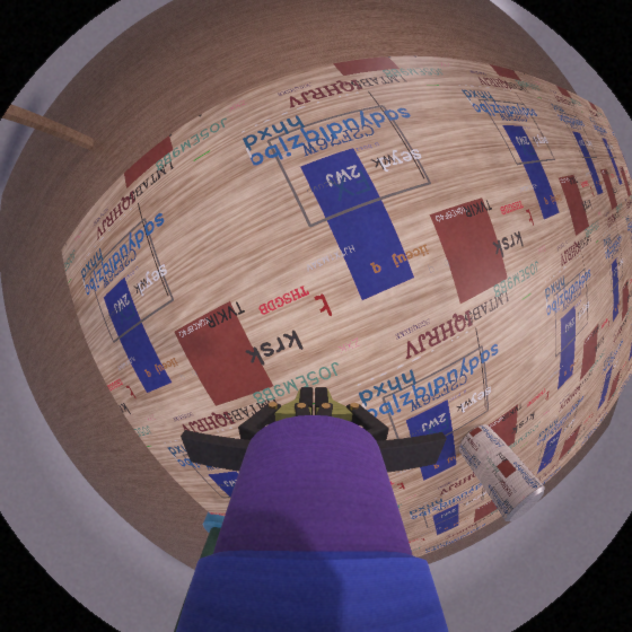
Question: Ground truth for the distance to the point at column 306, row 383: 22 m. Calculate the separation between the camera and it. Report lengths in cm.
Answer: 22 m can't be right. It looks like about 21.6 cm.

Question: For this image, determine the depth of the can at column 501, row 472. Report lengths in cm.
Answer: about 14.7 cm

